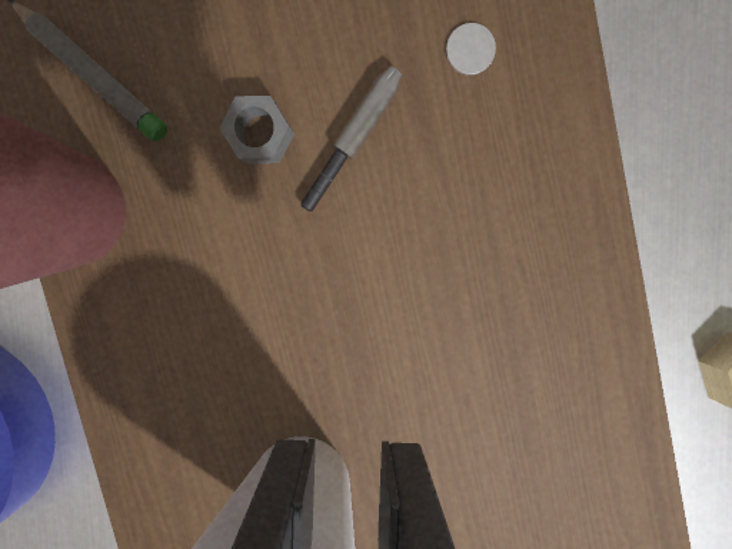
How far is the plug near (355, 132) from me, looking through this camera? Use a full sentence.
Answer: Measured from the camera, the plug near (355, 132) is 7.2 inches away.
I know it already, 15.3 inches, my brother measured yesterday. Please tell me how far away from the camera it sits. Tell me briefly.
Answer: The scene depth at the plug near (355, 132) is 15.3 inches.
